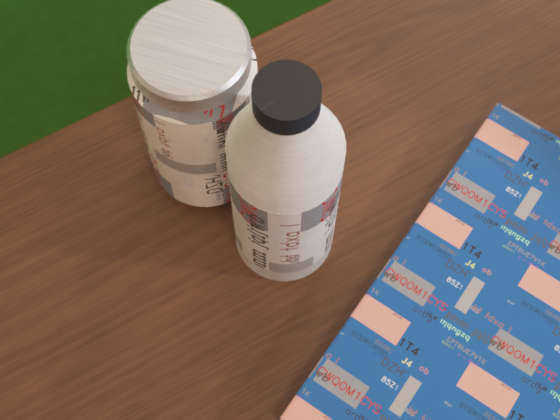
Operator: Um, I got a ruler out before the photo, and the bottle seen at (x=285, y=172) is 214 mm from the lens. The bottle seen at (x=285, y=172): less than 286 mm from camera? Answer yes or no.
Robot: yes
